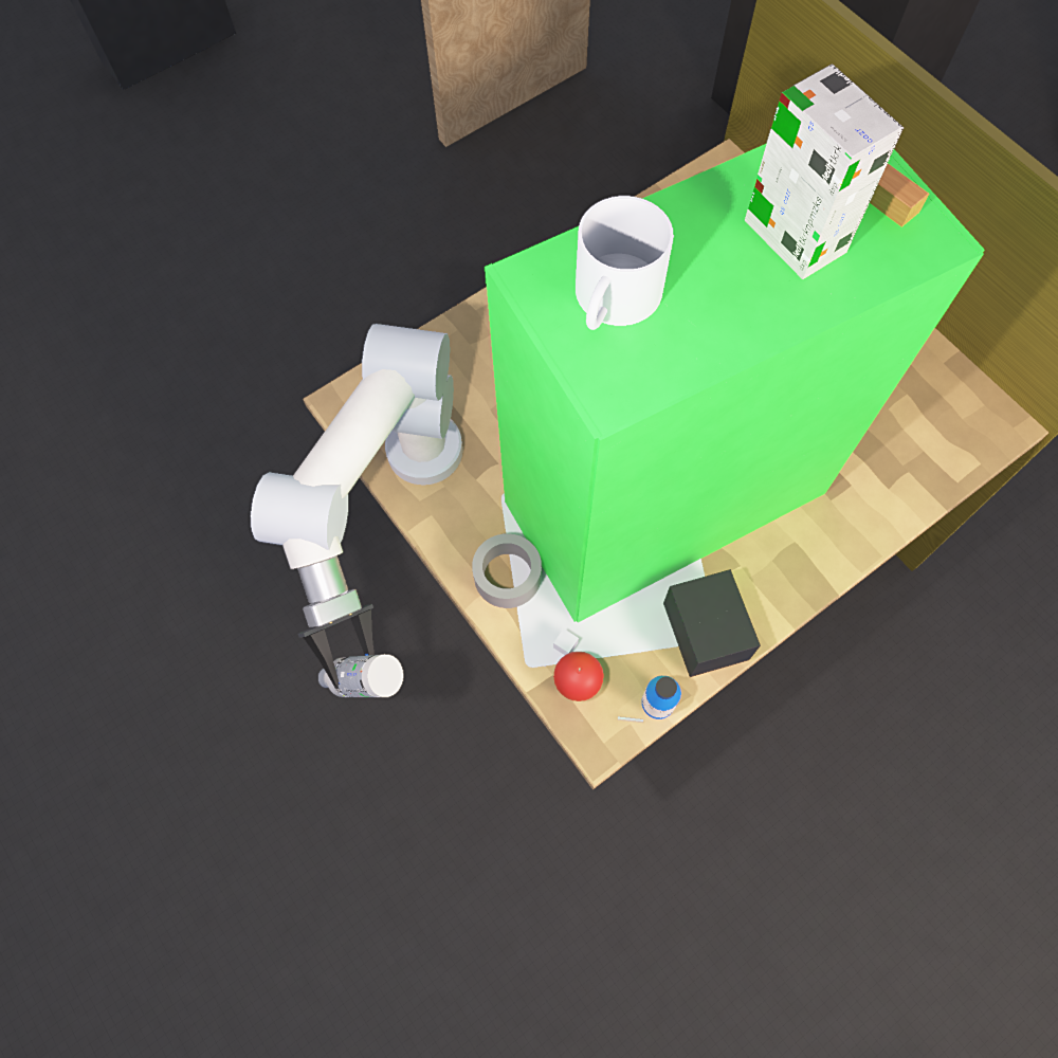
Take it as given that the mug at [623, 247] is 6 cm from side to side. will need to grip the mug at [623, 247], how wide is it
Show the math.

Physical size = 6.0 cm (as stated)
Answer: 6.0 cm
